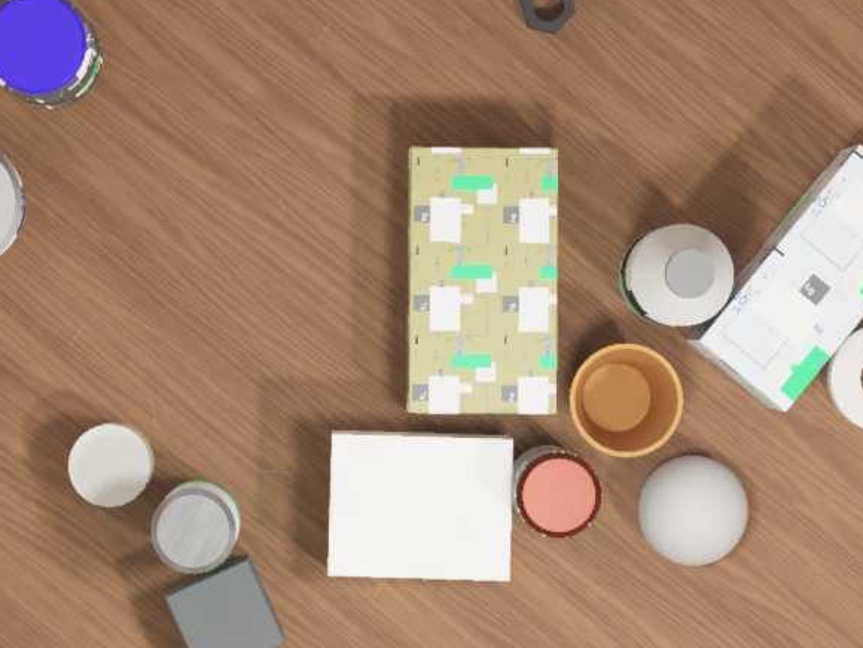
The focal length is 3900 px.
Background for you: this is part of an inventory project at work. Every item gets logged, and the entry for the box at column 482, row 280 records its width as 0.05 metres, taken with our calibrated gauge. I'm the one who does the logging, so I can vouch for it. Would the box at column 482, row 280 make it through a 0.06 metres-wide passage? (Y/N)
Y
